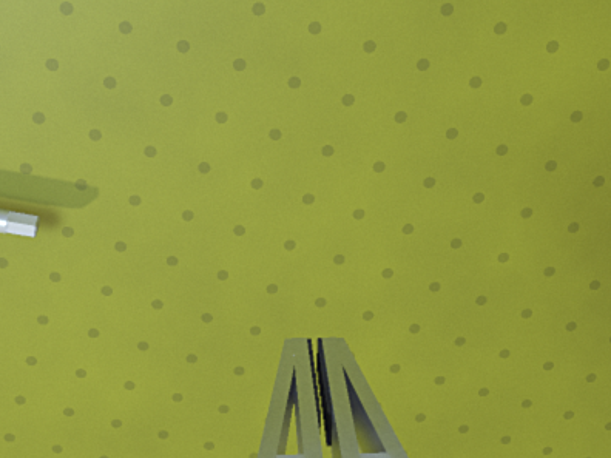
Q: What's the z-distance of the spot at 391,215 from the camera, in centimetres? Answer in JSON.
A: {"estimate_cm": 31}
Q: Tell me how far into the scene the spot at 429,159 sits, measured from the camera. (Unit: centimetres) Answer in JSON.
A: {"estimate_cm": 30}
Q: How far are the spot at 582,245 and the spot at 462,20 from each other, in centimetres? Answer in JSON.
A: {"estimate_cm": 10}
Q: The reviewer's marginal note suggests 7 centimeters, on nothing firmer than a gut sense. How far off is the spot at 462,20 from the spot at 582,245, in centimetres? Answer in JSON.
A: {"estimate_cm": 10}
